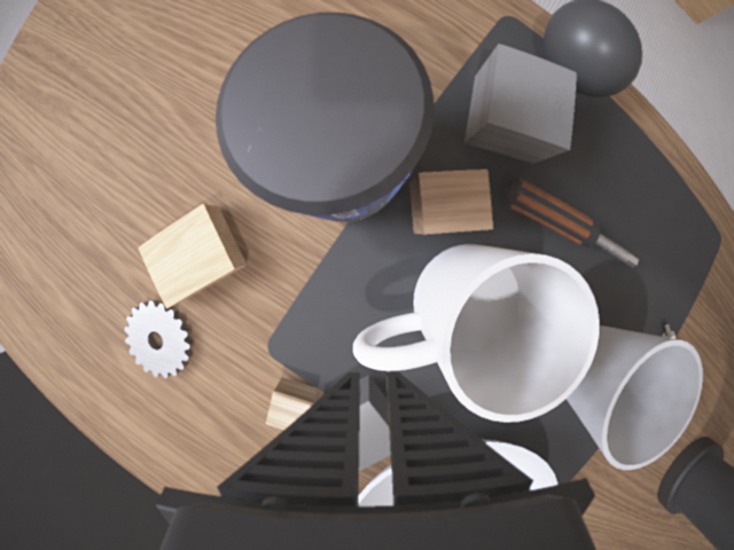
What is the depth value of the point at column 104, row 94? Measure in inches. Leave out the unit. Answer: 8.3
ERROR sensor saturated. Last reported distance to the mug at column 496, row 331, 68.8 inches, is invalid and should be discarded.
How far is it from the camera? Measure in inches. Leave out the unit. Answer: 8.8
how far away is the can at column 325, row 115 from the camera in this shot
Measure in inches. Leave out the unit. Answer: 4.2
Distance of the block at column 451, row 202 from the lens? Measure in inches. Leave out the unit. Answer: 6.9
